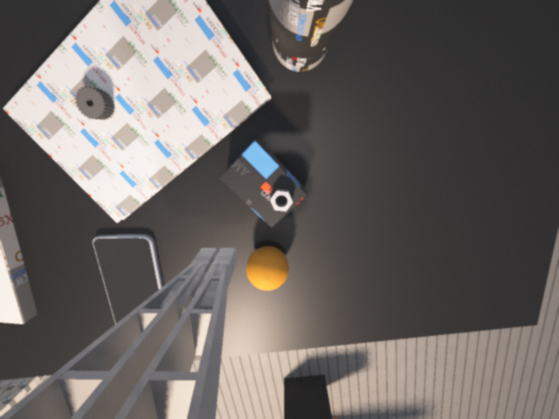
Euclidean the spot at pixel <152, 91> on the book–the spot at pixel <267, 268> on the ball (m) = 0.211
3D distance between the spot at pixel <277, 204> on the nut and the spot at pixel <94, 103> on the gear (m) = 0.196
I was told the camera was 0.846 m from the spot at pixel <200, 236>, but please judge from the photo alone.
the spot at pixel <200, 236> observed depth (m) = 0.287
